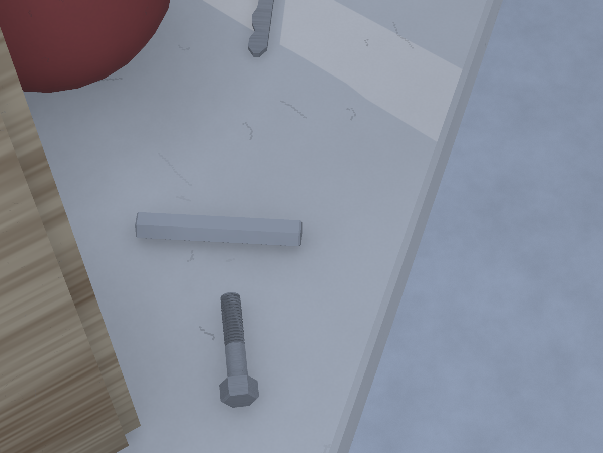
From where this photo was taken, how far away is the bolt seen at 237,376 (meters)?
0.348 m

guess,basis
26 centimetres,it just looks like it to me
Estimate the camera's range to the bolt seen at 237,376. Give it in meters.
0.348 m

